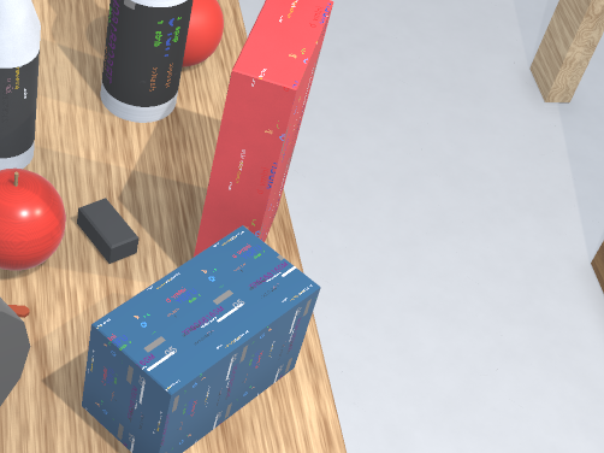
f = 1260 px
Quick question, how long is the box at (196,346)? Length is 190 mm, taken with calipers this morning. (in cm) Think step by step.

Real span = 19.0 cm (given)
No estimate is needed, so the answer is 19.0 cm.
